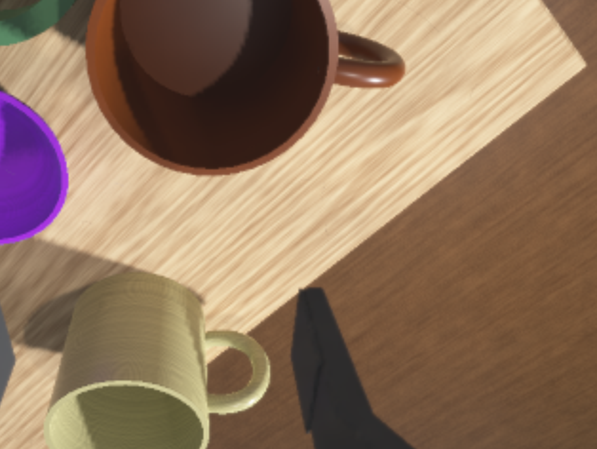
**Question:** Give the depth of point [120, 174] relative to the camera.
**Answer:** 27.4 centimeters

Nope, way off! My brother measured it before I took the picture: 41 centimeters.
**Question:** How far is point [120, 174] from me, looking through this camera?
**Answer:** 41 centimeters

